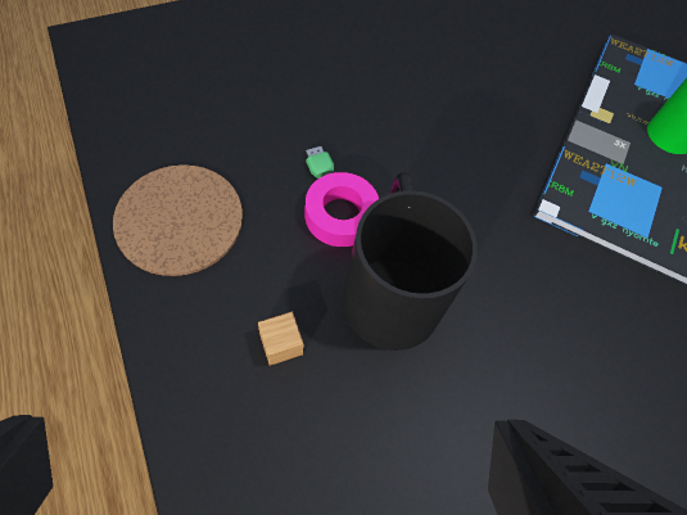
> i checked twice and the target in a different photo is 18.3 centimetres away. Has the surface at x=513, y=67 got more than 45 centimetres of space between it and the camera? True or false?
true
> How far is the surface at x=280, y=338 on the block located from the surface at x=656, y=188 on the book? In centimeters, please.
34.9 centimetres
